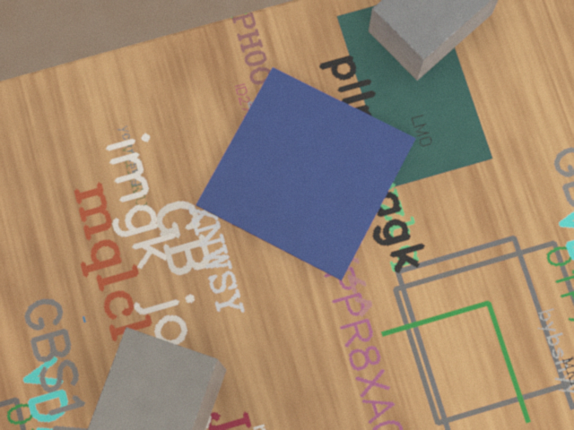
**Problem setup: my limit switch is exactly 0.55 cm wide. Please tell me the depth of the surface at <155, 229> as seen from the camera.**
The camera is 52.6 cm from the surface at <155, 229>.

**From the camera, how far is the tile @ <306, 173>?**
Its depth is about 52.8 cm.

